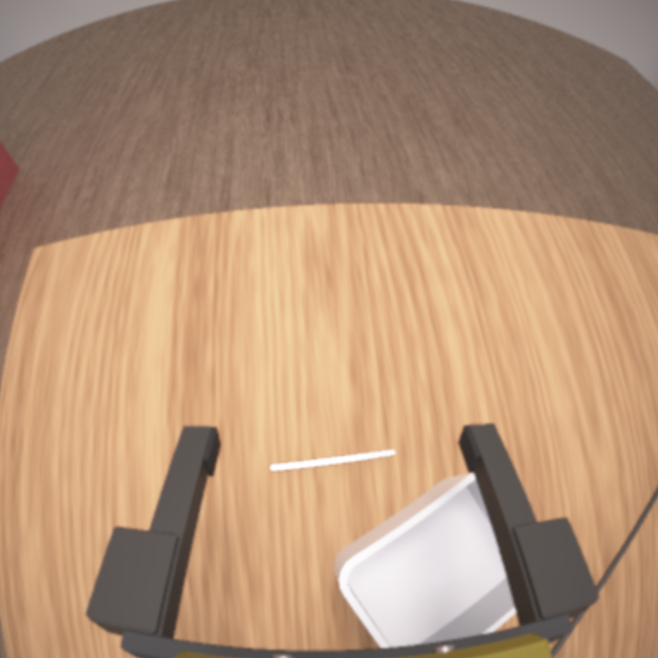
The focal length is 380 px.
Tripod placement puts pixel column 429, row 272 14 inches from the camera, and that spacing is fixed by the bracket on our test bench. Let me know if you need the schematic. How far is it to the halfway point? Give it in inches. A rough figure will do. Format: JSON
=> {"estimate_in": 7}
